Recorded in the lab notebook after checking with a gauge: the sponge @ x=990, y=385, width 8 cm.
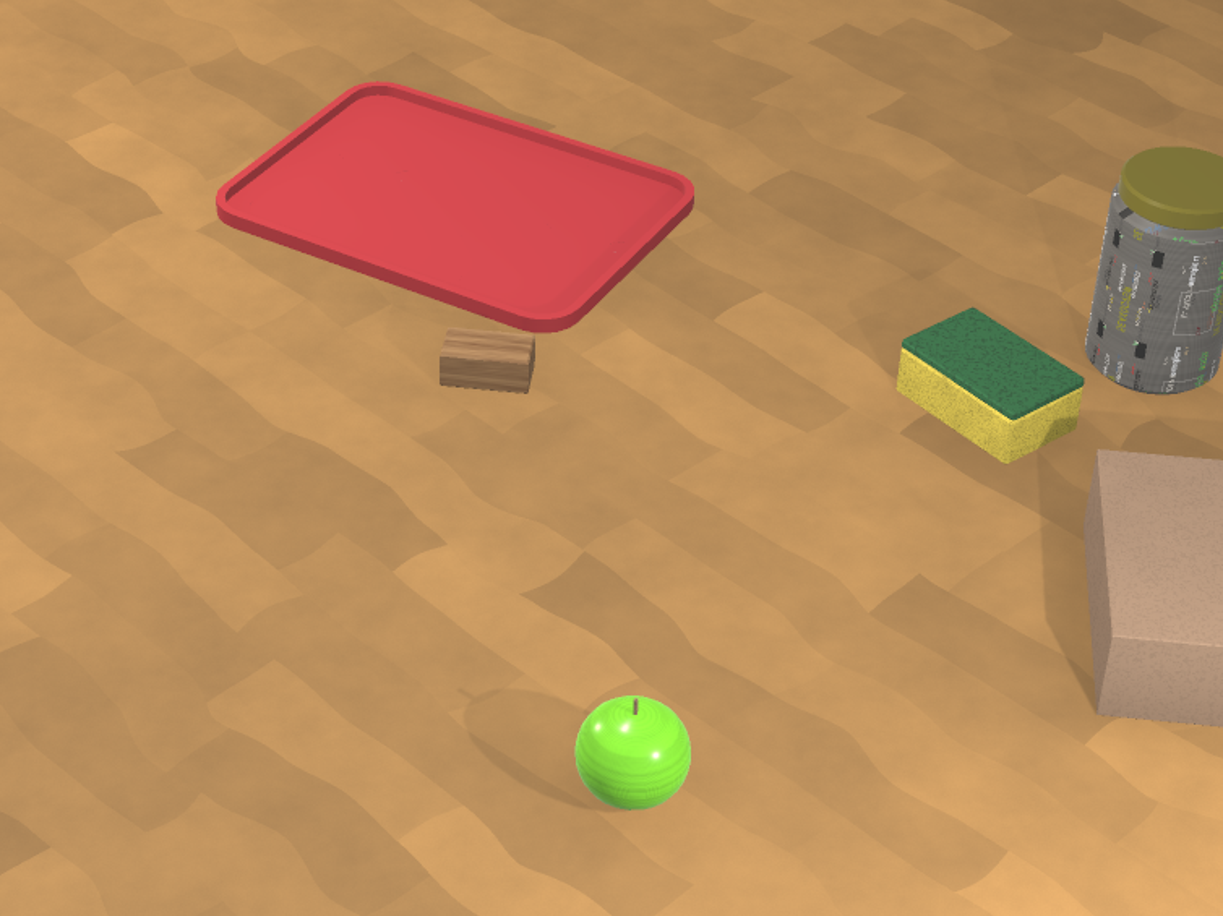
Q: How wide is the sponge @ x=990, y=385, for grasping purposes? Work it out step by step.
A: Physical size ≈ 8.0 cm (your figure)
Answer: 8.0 cm
